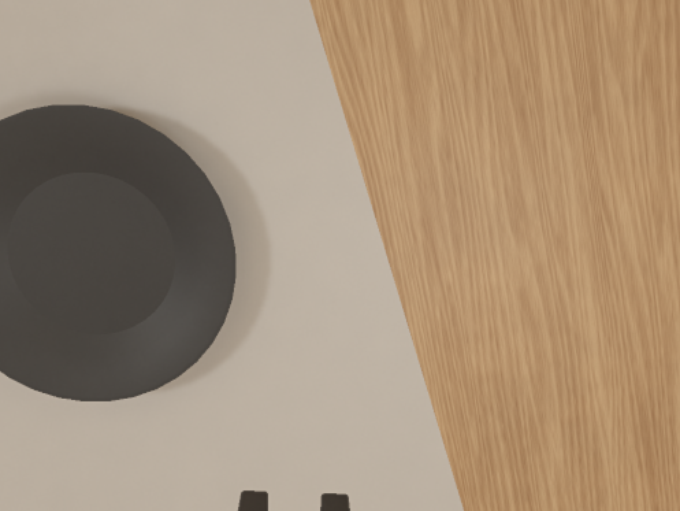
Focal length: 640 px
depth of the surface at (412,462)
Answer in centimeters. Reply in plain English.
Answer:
The range from the camera to the surface at (412,462) is 45.3 centimeters.
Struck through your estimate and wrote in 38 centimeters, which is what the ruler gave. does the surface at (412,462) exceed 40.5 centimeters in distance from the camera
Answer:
Nope.
